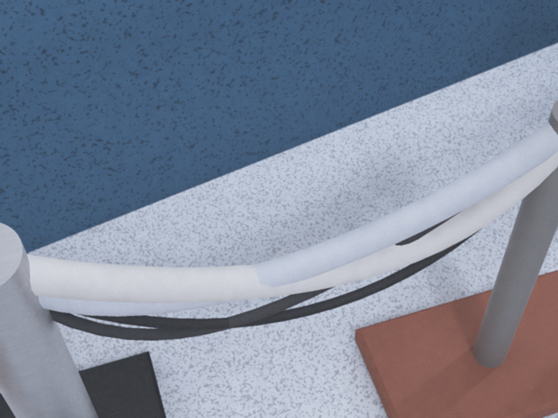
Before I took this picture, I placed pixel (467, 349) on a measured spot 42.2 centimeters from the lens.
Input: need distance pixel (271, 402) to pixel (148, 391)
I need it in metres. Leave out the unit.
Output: 0.06
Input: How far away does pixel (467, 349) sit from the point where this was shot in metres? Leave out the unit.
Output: 0.422
